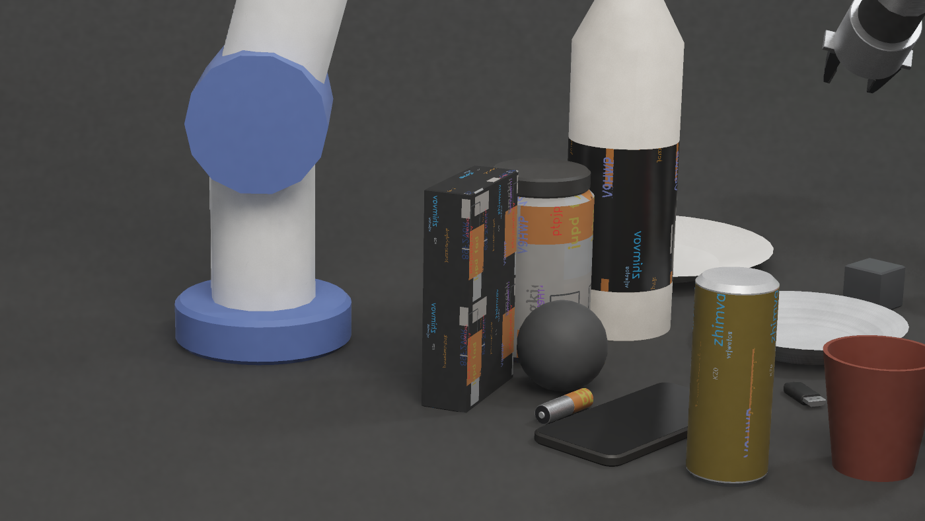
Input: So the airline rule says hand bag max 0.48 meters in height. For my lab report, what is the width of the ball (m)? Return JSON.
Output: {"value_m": 0.07}
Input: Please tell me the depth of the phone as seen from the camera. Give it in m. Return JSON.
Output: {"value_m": 1.32}
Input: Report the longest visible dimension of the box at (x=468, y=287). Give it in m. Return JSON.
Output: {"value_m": 0.17}
